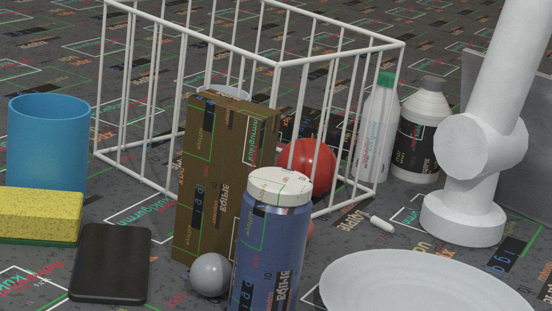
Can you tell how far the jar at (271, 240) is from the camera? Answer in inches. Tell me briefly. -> The depth is 29.9 inches.
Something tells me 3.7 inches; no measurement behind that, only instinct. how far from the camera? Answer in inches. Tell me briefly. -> Looks like 29.9 inches.
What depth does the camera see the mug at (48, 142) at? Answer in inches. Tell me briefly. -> 36.8 inches, roughly.
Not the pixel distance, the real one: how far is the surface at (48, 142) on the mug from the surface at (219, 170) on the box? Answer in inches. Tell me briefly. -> I get 8.3 inches.
